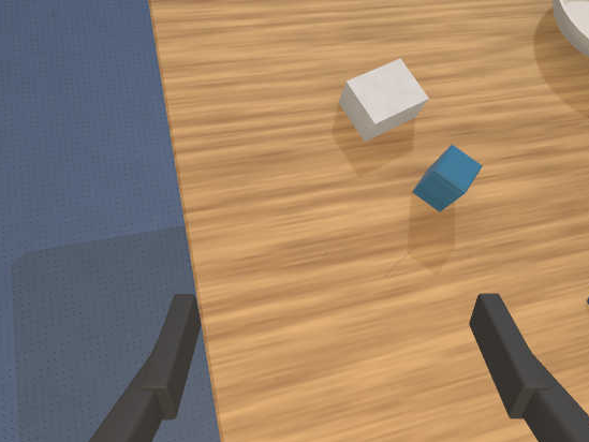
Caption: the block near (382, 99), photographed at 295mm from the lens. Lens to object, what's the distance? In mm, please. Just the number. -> 295
